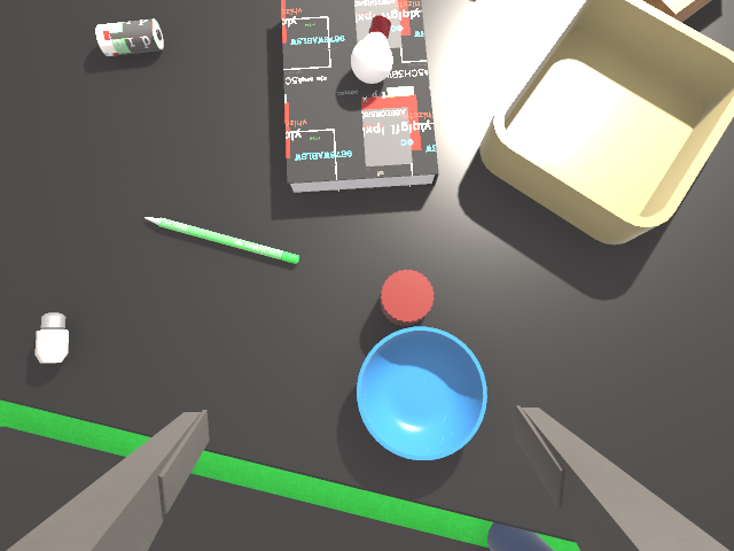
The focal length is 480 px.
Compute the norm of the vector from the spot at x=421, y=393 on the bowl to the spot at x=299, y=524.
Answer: 0.58 meters
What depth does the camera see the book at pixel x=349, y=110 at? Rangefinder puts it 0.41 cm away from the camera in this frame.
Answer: Roughly 0.41 meters. The 0.41 cm figure must have the wrong number or unit.
